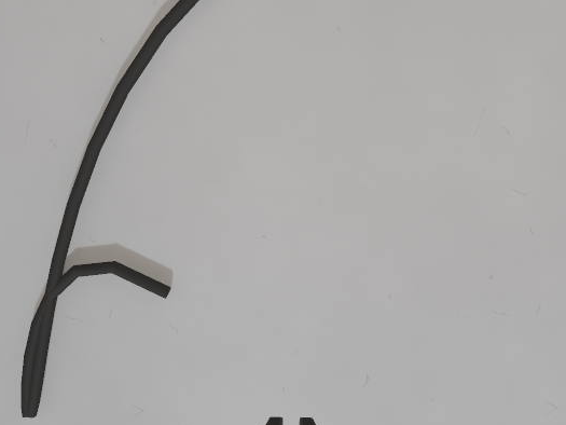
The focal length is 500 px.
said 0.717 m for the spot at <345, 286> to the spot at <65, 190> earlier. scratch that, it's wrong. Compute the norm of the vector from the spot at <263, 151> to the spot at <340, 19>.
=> 0.053 m
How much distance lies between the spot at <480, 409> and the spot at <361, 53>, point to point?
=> 0.144 m
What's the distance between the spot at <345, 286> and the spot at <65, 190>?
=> 0.111 m
